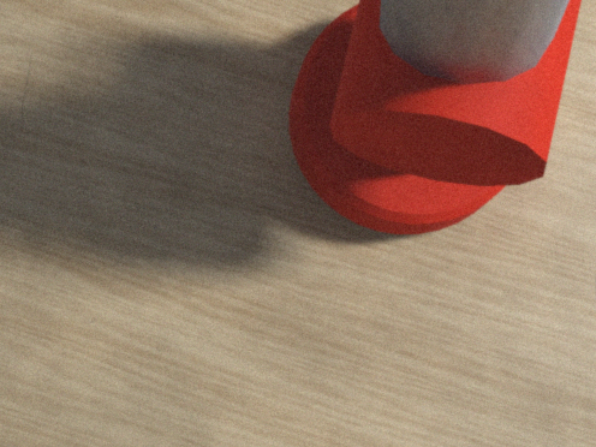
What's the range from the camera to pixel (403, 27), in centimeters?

approx. 47.4 cm

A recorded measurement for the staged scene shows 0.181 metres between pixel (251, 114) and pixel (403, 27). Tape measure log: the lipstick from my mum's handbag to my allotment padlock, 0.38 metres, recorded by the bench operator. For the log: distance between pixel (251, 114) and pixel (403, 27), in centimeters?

18.1 cm

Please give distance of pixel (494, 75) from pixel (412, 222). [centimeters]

approx. 13.6 cm

